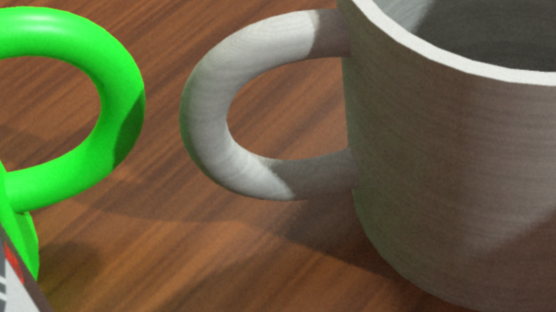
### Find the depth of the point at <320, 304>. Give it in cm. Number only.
22

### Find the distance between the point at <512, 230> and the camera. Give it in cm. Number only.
18.6

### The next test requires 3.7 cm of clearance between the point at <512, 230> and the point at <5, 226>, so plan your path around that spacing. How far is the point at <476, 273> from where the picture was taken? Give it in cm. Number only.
20.2

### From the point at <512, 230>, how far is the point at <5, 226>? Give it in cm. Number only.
11.3

